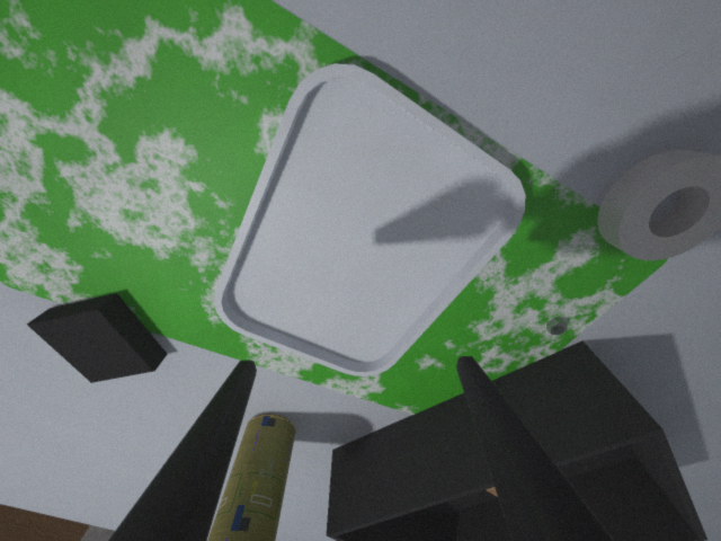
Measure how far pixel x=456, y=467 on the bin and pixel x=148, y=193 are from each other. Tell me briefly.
Just about 12.4 inches.
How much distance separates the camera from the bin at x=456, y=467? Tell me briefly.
The camera is 9.8 inches from the bin at x=456, y=467.
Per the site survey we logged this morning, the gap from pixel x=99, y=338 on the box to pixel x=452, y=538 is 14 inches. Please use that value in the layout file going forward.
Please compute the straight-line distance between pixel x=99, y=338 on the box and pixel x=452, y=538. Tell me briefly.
The answer is 14 inches.
